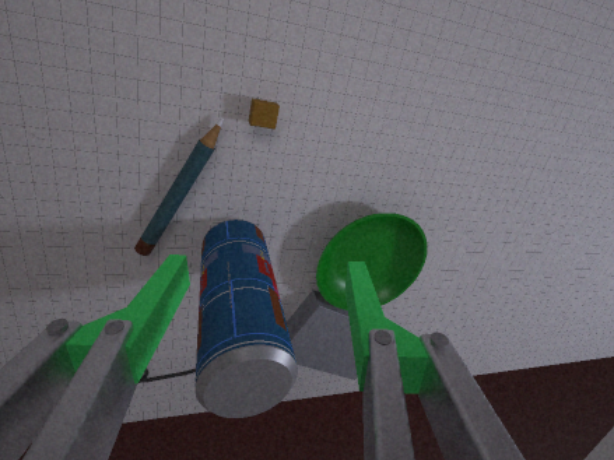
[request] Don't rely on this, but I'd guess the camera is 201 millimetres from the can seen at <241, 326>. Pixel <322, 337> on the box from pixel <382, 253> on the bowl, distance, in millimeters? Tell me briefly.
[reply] Somewhere around 104 millimetres.
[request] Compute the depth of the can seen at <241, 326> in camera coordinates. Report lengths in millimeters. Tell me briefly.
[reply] It's about 177 millimetres away.
